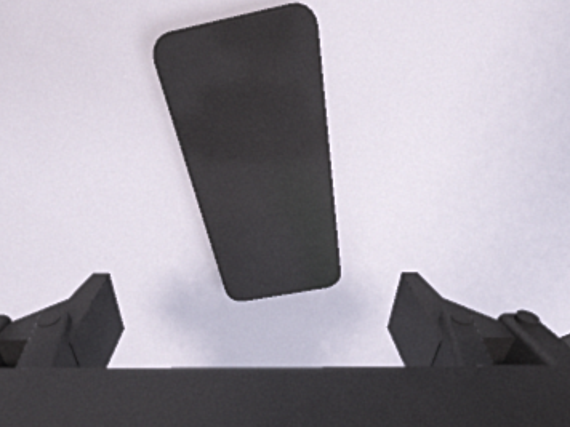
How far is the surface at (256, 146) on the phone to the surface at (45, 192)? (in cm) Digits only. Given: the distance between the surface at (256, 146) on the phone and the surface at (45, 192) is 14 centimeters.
14
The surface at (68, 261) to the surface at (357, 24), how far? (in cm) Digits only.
23.8
